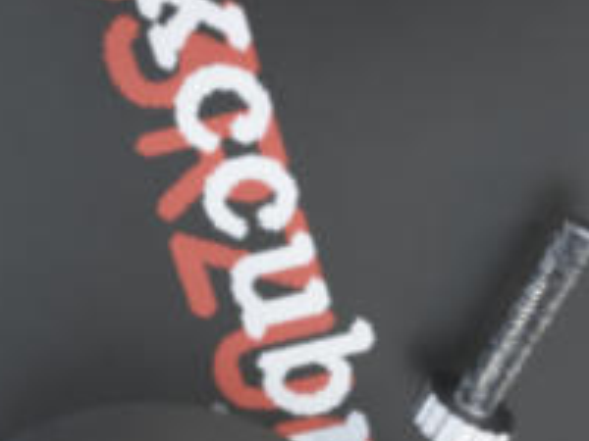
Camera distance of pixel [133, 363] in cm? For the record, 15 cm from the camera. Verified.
According to the information above, 15 cm.
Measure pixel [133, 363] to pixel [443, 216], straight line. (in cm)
3.4 cm
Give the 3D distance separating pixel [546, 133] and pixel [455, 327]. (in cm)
2.1 cm
